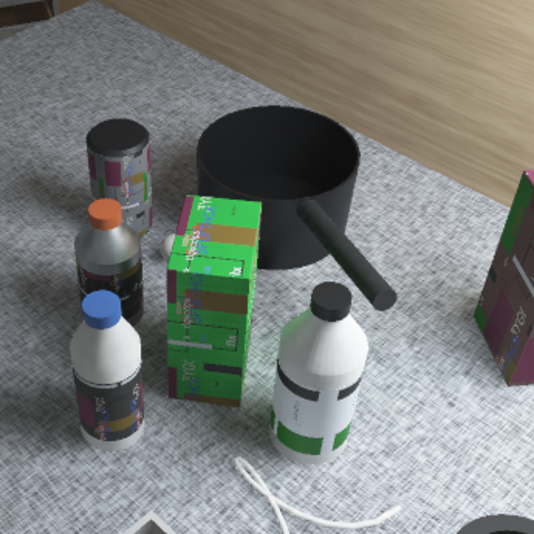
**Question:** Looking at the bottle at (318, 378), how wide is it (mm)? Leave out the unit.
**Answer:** 66

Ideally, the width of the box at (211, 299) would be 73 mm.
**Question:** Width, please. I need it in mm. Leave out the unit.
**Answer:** 70

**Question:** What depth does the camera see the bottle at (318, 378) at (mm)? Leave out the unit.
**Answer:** 669

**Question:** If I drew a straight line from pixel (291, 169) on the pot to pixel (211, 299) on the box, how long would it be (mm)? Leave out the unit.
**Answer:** 372

